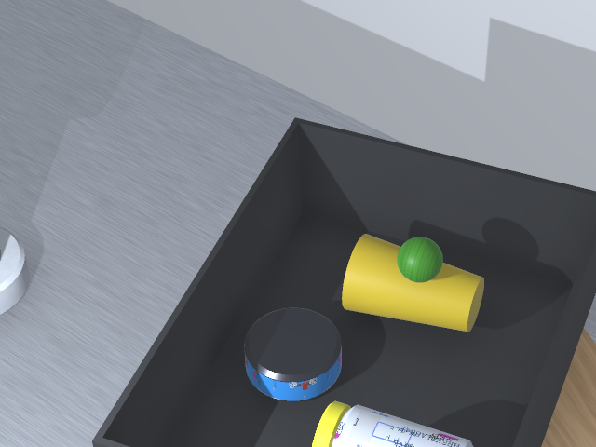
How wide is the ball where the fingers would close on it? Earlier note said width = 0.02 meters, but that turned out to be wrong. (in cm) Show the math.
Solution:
Depth ≈ 124.1 cm
Endpoints: (399, 269), (439, 249)
Size in pixels = √((439 − 399)² + (269 − 249)²) = 45 px
Focal length ≈ 1440 px
Physical size = depth × size in pixels / focal length = 124.1 × 45 / 1440 = 3.9 cm
